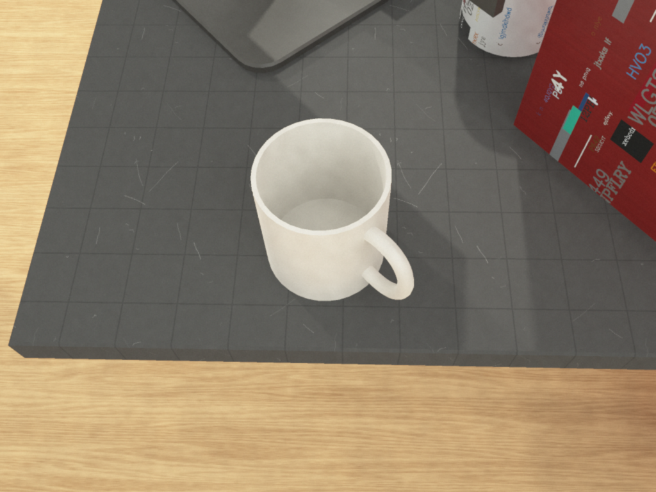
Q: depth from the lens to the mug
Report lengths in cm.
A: 48.3 cm
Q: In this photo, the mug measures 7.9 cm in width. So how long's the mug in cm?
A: 12.1 cm
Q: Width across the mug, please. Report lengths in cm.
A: 7.9 cm
